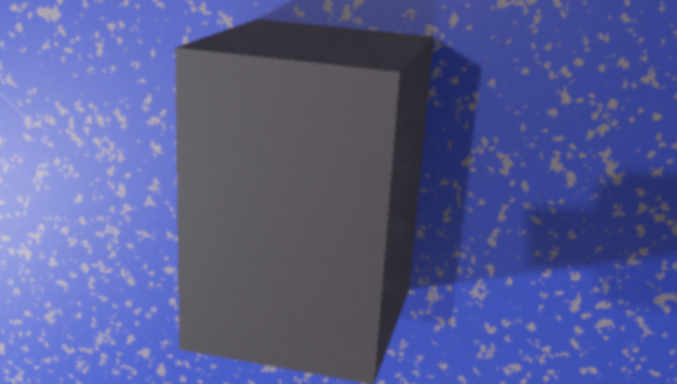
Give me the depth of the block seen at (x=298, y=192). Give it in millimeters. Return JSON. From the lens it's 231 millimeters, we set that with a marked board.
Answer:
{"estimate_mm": 231}
